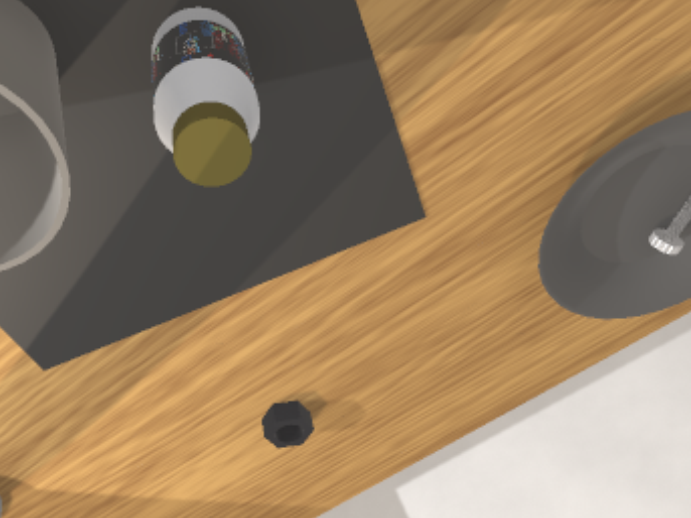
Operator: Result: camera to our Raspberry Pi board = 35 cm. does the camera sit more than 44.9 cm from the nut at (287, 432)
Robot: Yep.
